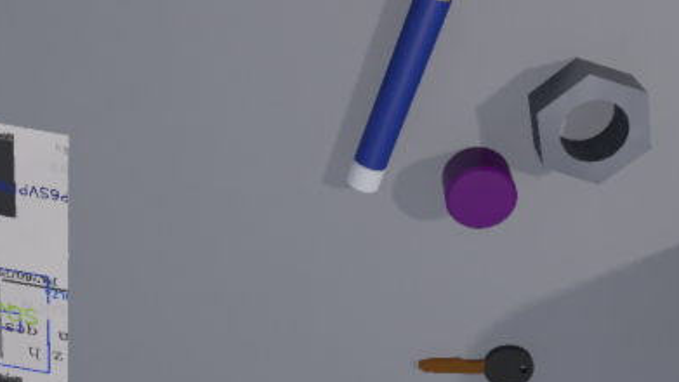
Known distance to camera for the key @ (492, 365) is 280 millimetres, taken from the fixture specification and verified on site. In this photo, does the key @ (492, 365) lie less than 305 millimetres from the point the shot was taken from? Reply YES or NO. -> YES.
